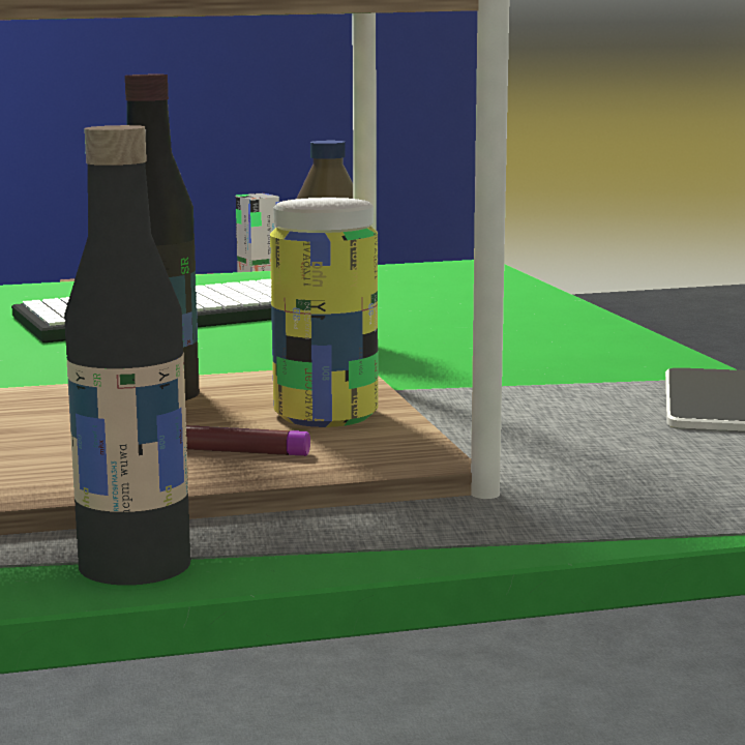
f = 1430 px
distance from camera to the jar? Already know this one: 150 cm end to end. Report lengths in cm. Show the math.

150 cm can't be right, so I'll go by the picture.
Actual size: about 15.2 cm
Endpoints: (323, 198), (323, 426)
Size in pixels = 426 - 198 = 228 px
Depth = focal length * actual size / size in pixels = 1430 * 15.2 / 228 = 95.3 cm
